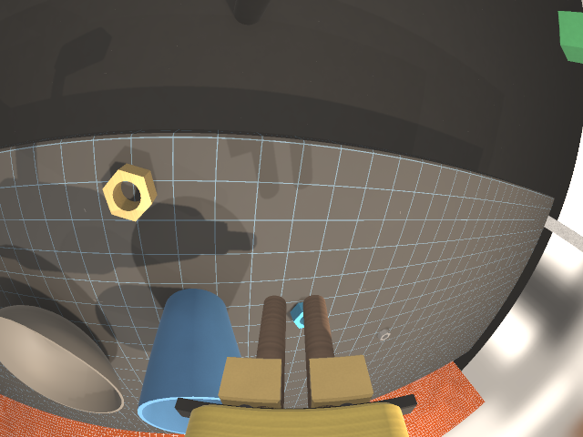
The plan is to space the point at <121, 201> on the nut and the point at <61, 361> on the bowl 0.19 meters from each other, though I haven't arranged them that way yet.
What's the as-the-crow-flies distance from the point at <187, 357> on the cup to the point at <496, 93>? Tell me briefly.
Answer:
~1.658 meters
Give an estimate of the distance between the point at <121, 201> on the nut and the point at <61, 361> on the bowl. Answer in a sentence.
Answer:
They're about 0.272 meters apart.
